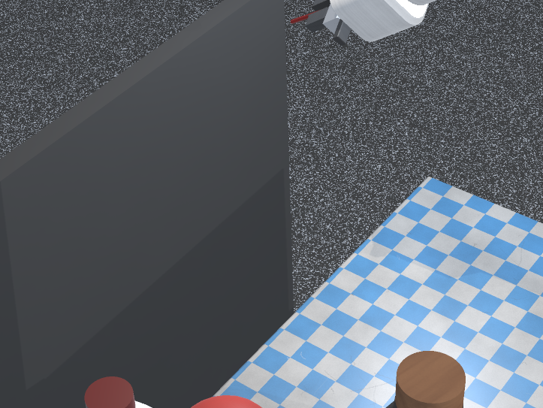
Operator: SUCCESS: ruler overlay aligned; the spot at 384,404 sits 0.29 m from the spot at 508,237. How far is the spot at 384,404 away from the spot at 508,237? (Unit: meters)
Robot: 0.29 m.
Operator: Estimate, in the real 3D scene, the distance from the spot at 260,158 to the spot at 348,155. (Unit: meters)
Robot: 1.83 m.
